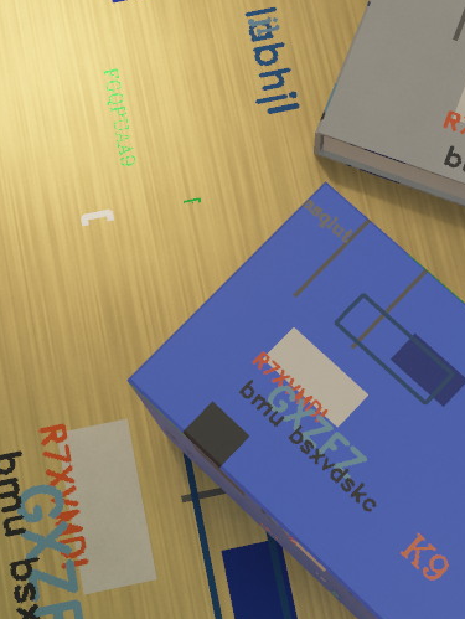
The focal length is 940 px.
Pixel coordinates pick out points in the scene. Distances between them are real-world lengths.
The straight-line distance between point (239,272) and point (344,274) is 2.5 cm.
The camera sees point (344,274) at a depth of 22.5 cm.
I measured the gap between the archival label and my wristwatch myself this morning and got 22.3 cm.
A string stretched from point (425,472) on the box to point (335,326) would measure 4 cm.
